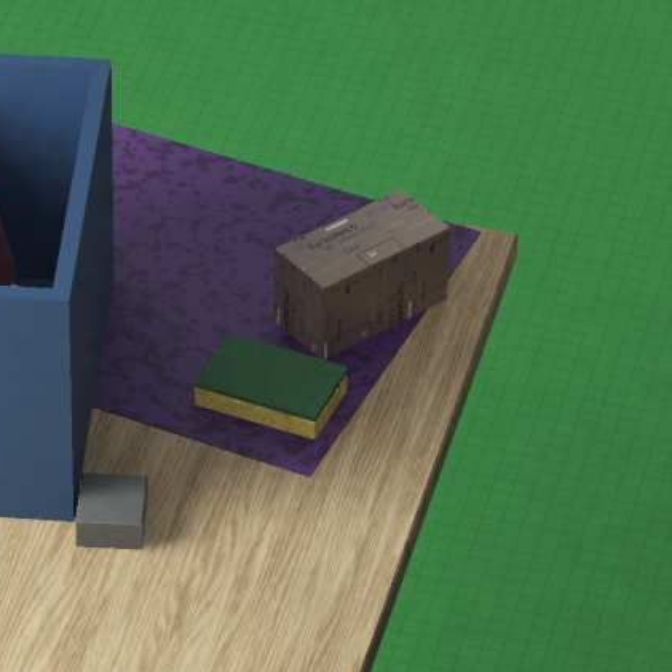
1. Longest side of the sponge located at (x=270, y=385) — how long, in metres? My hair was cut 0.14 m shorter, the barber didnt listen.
about 0.11 m
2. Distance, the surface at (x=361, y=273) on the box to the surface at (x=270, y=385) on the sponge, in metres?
about 0.12 m
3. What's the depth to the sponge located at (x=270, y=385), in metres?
about 3.43 m
